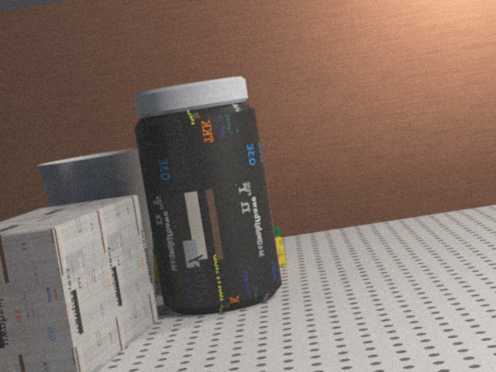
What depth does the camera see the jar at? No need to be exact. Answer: 57 cm
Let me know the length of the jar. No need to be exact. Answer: 13 cm
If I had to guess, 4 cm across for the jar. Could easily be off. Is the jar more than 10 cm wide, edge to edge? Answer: no
